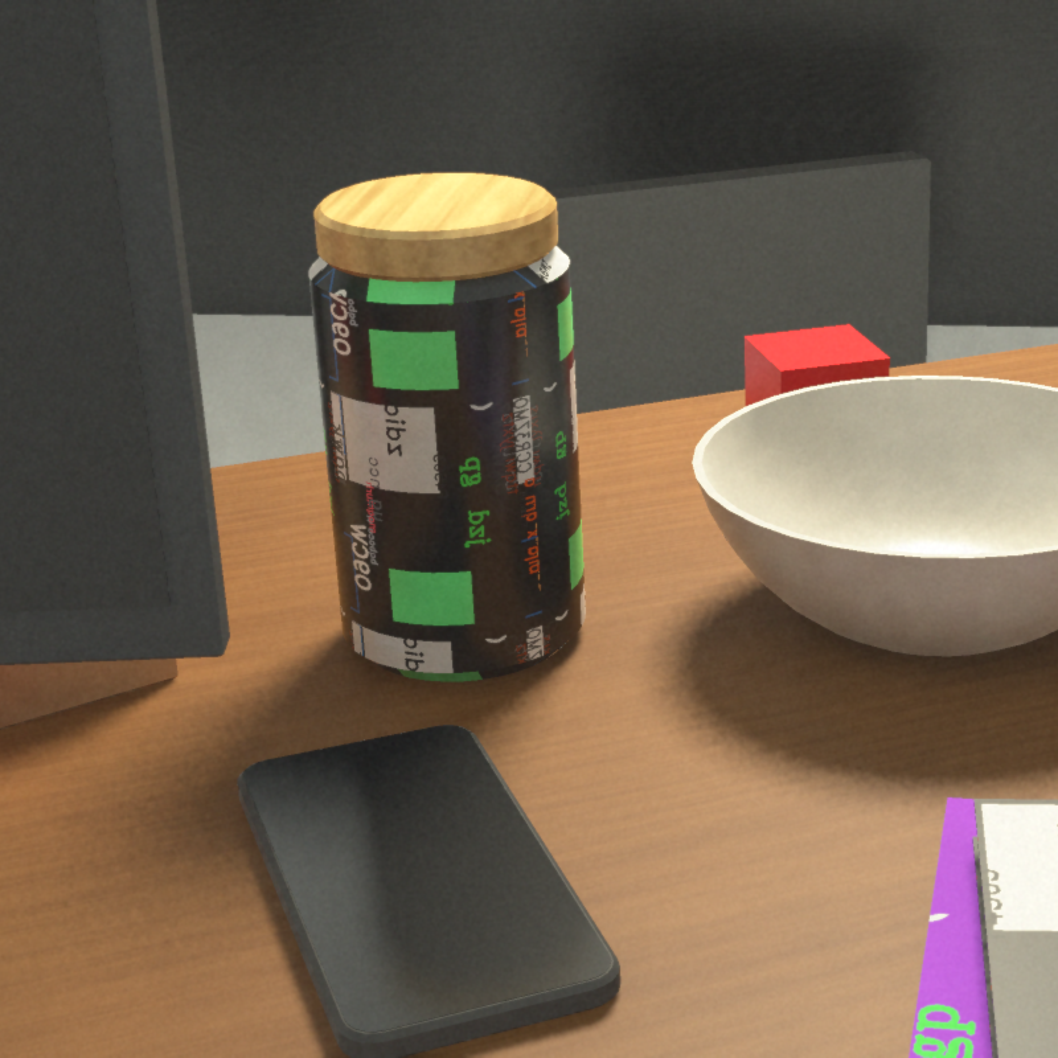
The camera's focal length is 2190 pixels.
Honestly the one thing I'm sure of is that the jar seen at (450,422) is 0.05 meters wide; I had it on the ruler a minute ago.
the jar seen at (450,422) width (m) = 0.05
